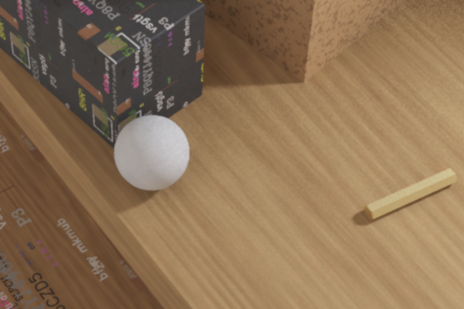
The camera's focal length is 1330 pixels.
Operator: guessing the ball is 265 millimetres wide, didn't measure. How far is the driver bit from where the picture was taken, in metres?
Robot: 0.698
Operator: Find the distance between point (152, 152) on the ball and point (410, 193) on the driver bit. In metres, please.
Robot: 0.139
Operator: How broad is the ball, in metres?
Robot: 0.039
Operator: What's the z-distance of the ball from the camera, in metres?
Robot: 0.683
